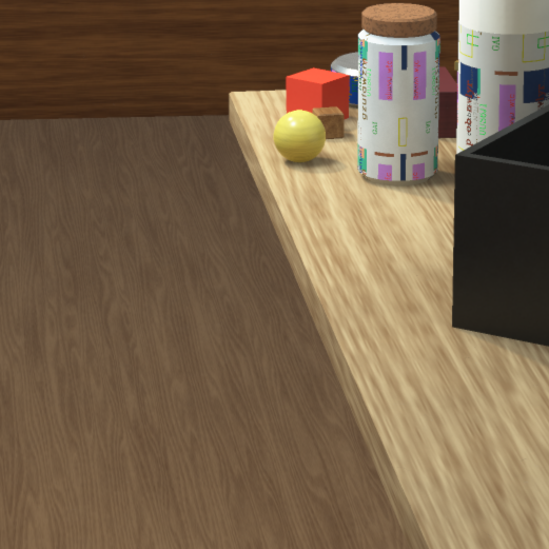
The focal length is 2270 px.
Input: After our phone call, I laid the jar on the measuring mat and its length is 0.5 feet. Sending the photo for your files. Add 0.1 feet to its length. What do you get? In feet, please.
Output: 0.6 feet
